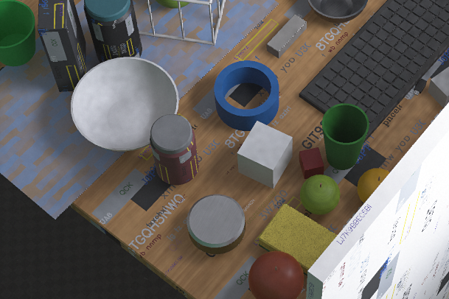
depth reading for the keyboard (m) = 1.77
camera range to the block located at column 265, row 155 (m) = 1.62
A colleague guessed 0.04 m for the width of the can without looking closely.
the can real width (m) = 0.08
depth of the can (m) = 1.6
